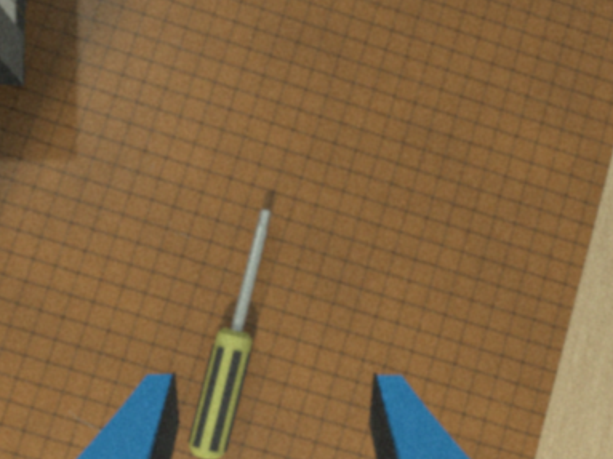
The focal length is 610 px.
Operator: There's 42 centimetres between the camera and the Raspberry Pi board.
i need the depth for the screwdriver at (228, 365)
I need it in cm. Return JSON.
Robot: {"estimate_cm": 31.6}
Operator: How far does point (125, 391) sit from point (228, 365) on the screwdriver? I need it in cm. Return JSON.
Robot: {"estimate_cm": 6.1}
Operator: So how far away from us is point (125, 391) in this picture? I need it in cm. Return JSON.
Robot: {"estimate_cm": 32.7}
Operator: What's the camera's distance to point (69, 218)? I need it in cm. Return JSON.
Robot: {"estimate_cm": 33.9}
